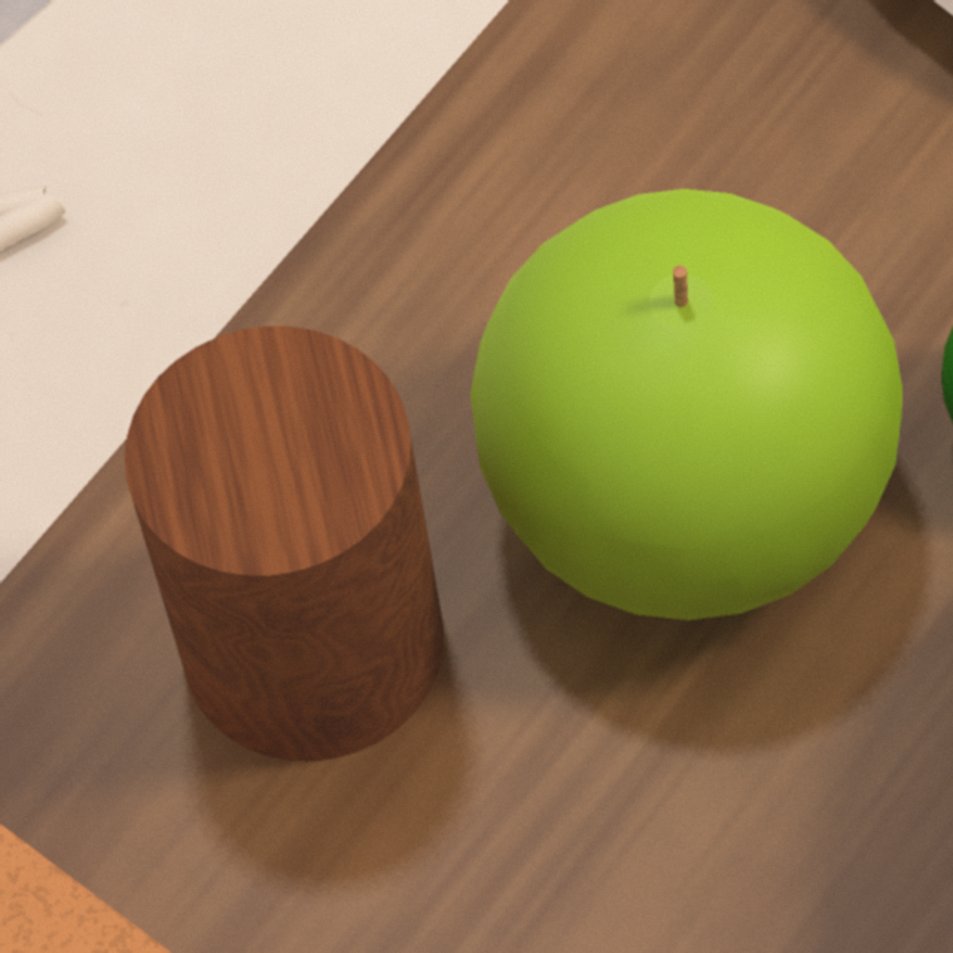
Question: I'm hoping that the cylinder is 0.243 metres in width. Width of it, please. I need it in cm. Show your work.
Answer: Depth ~ 73.6 cm
Edge pixels: (158, 583), (422, 503)
Size in pixels = sqrt((422 - 158)**2 + (583 - 503)**2) = 276 px
Focal length ~ 4130 px
Real size = depth * size in pixels / focal length = 73.6 * 276 / 4130 = 4.9 cm
